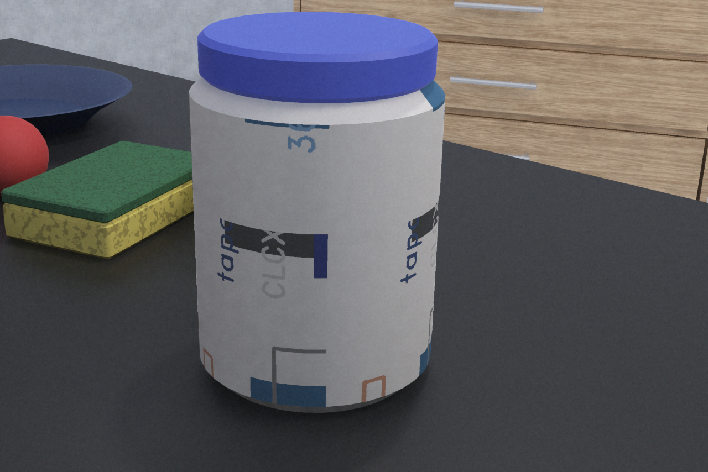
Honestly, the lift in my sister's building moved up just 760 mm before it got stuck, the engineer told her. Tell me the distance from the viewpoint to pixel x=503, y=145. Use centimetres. Approx. 194.3 cm.
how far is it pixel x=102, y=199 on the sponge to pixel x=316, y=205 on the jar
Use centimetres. Approx. 18.7 cm.
